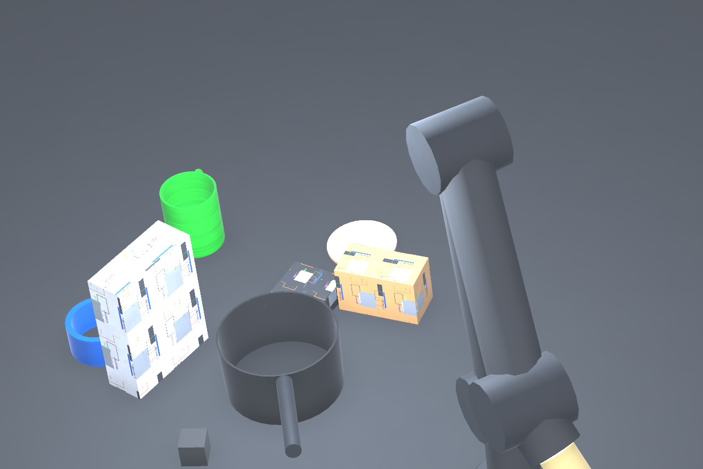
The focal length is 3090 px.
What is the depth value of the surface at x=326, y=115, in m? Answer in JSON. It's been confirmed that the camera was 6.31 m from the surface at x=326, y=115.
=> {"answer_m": 6.31}
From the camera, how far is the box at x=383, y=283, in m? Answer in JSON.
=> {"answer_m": 5.77}
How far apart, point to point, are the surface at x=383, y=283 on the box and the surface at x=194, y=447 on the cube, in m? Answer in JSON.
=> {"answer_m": 0.5}
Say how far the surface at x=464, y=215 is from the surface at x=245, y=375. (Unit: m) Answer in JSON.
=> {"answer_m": 0.79}
